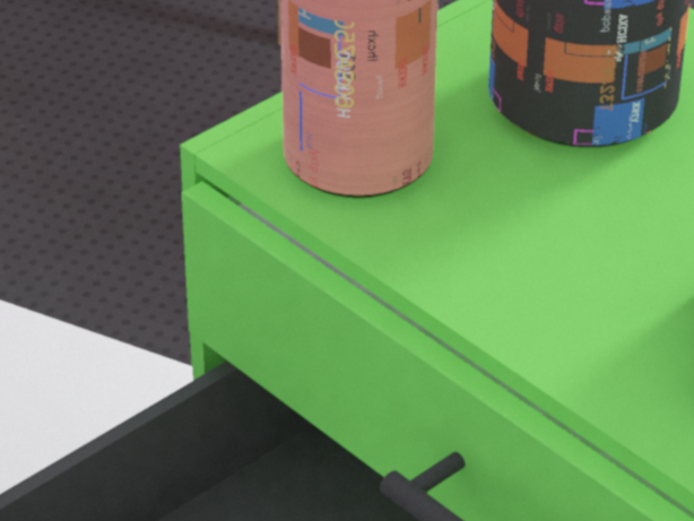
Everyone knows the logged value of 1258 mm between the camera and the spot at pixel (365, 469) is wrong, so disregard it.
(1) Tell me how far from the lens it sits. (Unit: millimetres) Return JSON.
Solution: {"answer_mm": 1182}
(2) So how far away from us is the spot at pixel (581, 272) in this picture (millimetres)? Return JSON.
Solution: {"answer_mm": 1004}
